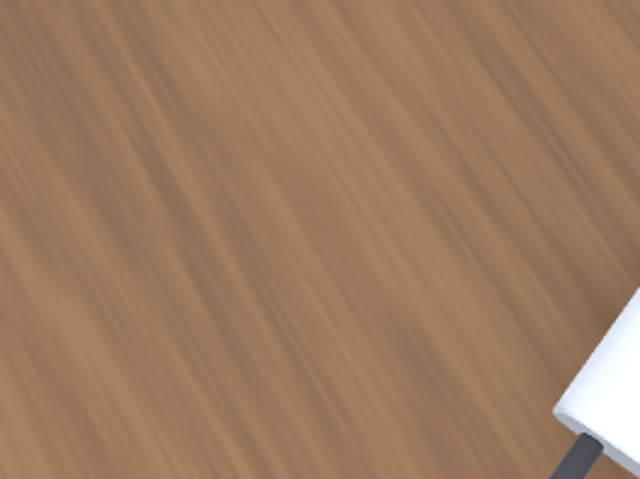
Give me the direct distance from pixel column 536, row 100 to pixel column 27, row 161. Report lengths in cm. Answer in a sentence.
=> It's about 9.7 cm.
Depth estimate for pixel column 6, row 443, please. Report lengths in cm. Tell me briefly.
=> Depth: 22.5 cm.
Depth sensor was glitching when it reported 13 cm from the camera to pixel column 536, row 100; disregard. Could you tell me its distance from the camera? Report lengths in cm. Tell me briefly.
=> Close to 23.3 cm.
